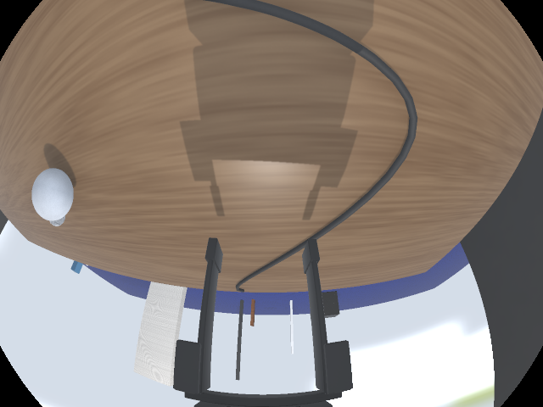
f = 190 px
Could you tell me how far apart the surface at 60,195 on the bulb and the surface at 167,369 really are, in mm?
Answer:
about 2245 mm
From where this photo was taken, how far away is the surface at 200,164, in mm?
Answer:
about 113 mm
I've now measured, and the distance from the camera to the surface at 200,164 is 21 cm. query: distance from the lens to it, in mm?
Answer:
210 mm
